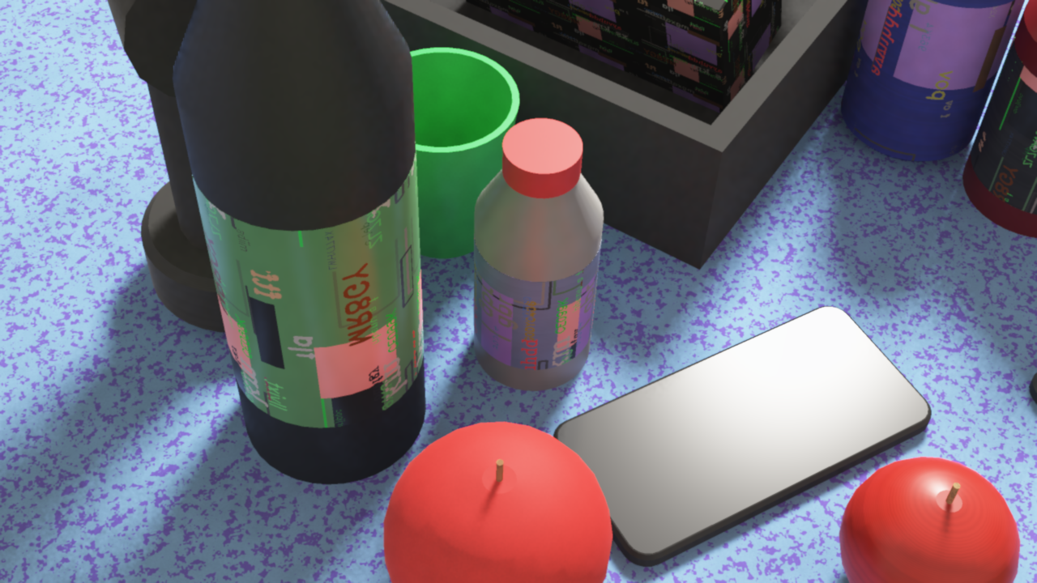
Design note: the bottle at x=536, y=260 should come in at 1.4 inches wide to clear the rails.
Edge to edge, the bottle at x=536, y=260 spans 2 inches.
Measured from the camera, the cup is 25.2 inches away.
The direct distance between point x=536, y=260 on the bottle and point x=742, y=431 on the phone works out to 4.7 inches.
